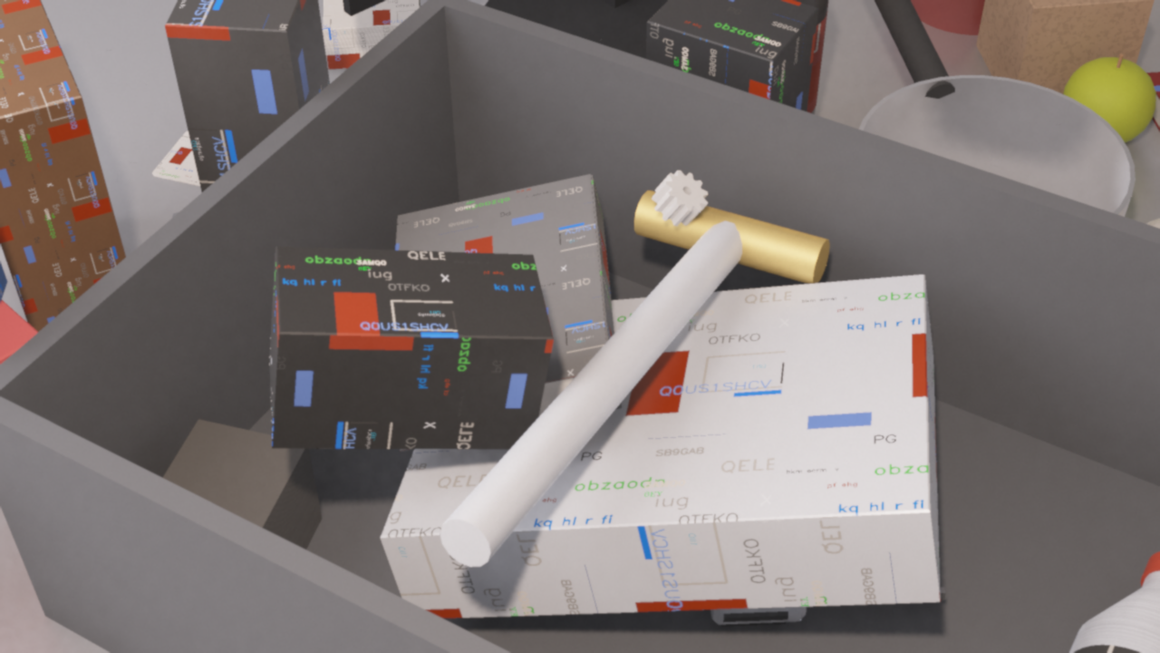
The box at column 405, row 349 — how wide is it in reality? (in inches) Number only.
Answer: 5.1
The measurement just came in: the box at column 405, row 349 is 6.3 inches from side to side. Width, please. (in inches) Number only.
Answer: 6.3
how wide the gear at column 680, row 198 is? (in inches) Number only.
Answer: 1.3
